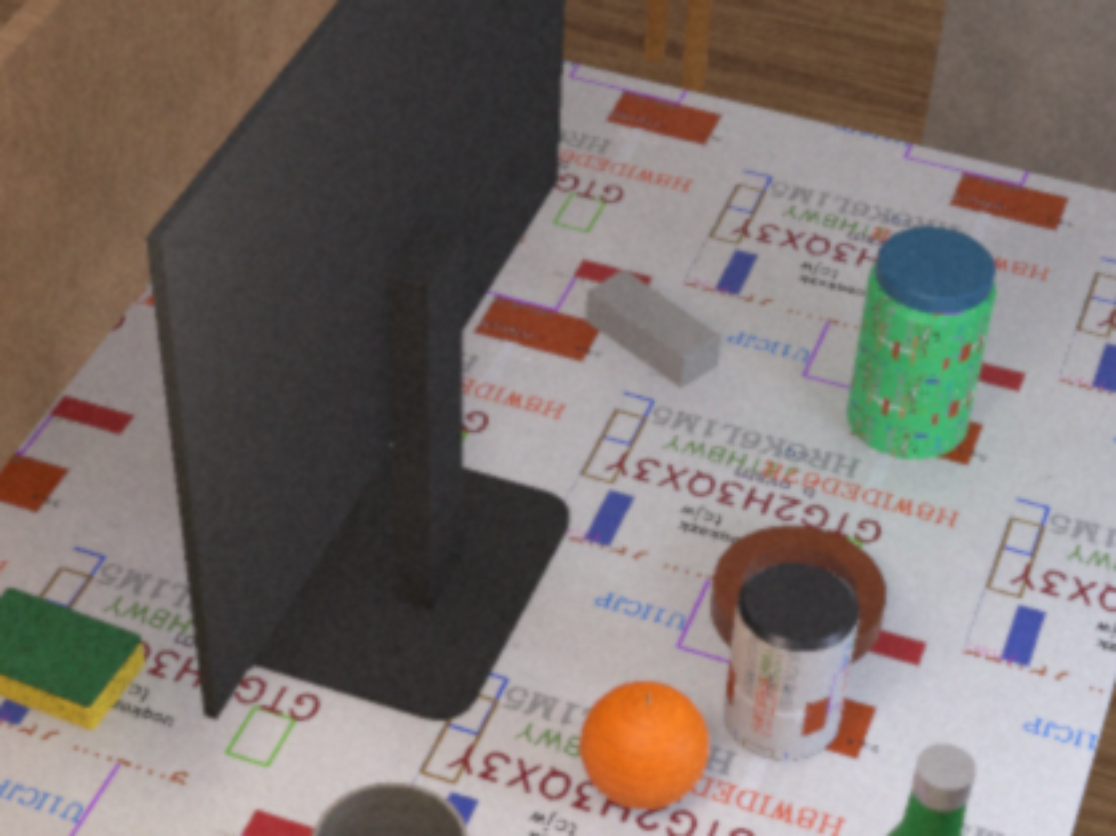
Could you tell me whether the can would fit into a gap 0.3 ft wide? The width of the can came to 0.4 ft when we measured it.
Nope

